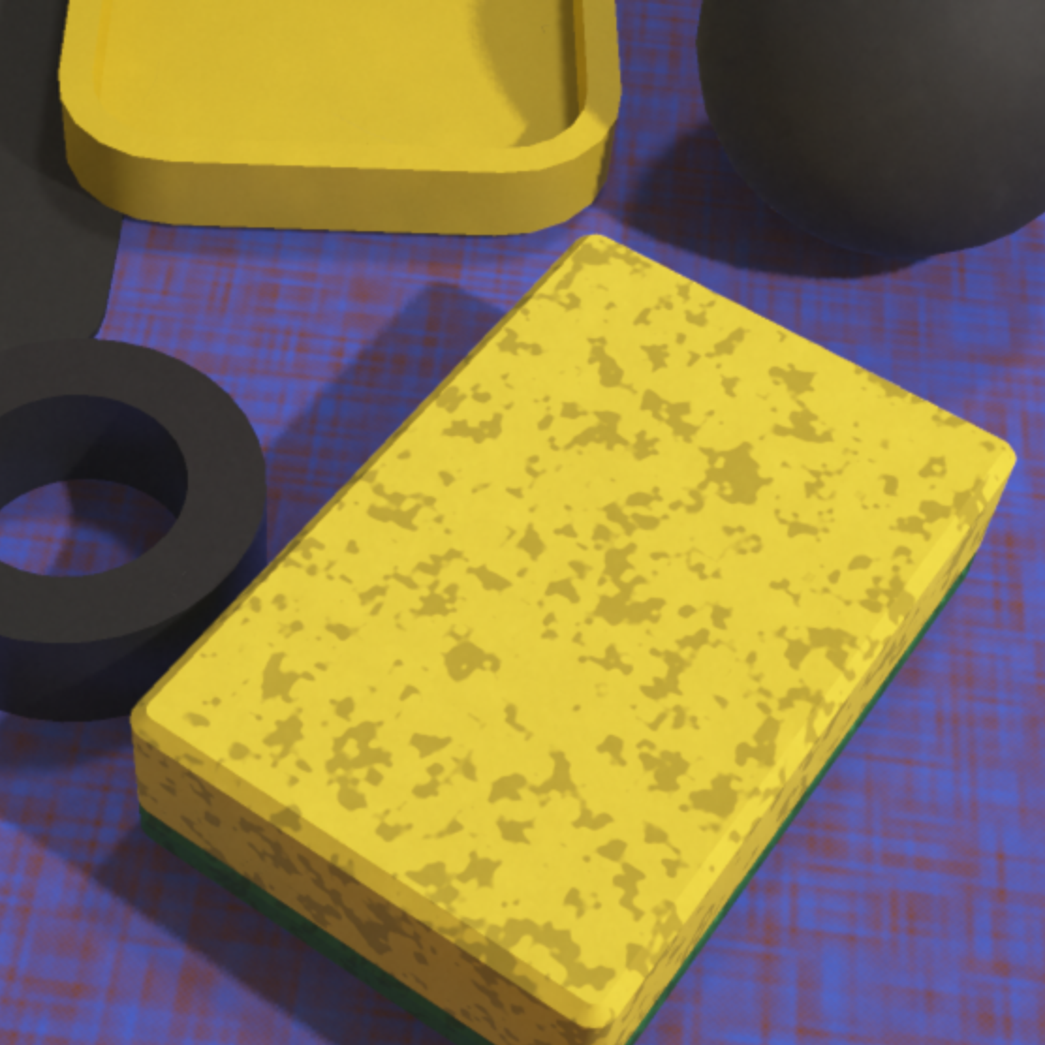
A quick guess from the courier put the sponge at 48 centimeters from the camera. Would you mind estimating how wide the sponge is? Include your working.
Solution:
Depth ≈ 29.0 cm
Edges: (351, 480), (805, 801)
Size in pixels = √((805 − 351)² + (801 − 480)²) = 556 px
Focal length ≈ 2230 px
Physical size = depth × size in pixels / focal length = 29.0 × 556 / 2230 = 7.2 cm
